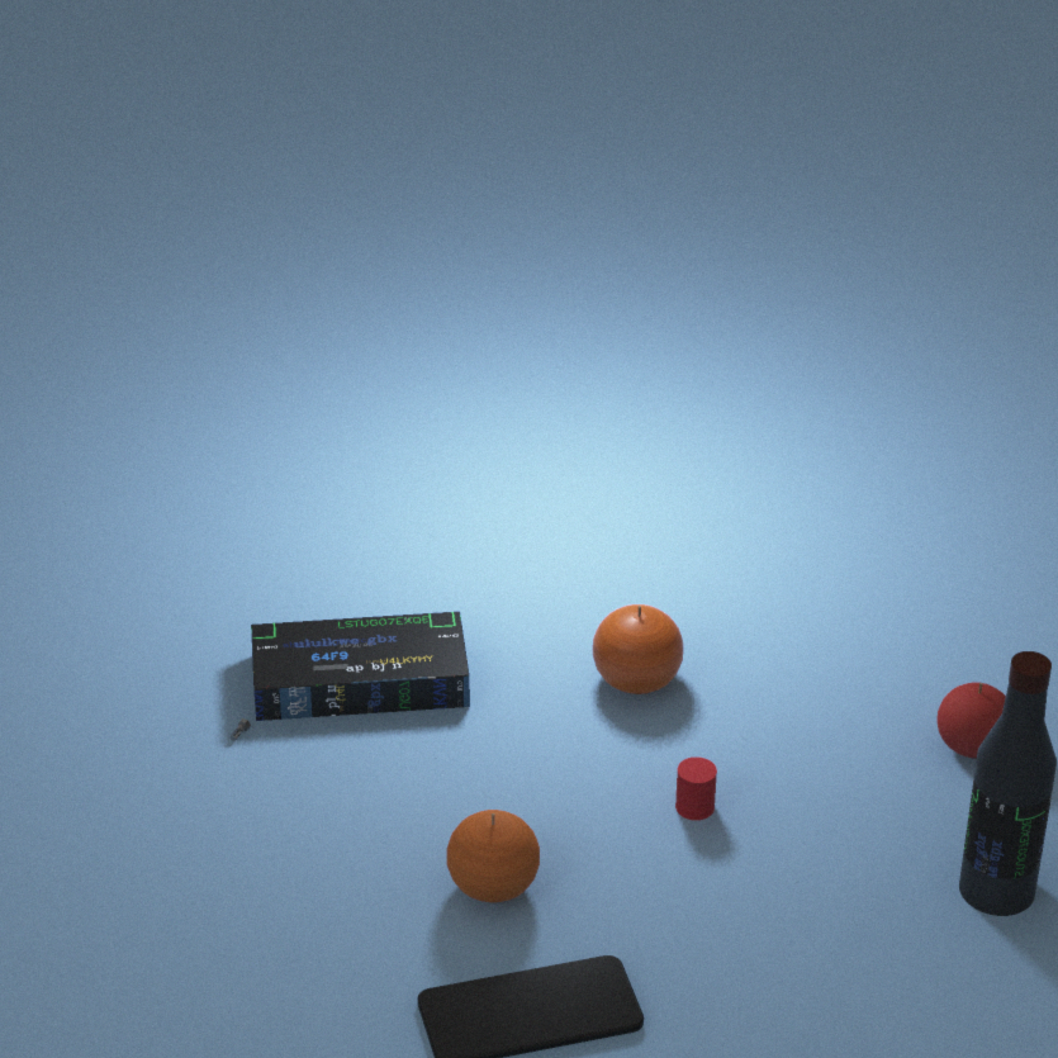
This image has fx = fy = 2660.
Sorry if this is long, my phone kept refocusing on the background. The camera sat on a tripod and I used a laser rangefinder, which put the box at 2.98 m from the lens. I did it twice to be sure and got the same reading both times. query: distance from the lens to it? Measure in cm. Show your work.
Distance from the camera = 298.0 cm (given)
So the depth is 298.0 cm.
